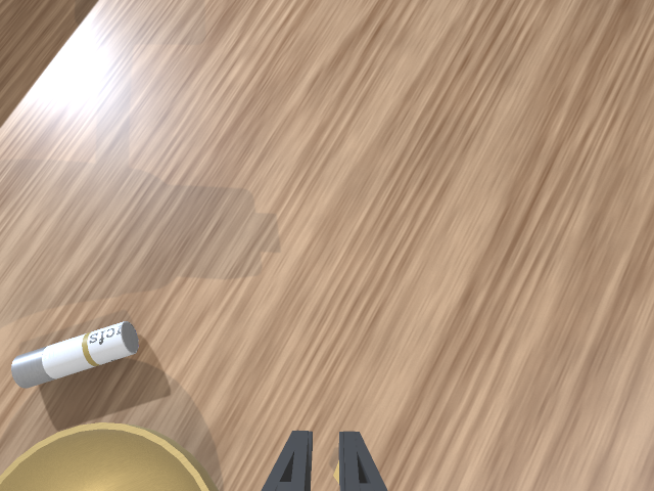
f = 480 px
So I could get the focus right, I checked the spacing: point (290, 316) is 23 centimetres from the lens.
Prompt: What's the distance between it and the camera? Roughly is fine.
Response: The camera is 23 centimetres from point (290, 316).

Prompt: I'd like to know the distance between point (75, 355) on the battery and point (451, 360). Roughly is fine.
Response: It comes to 17 centimetres.

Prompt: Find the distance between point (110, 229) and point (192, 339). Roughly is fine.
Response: 8 centimetres

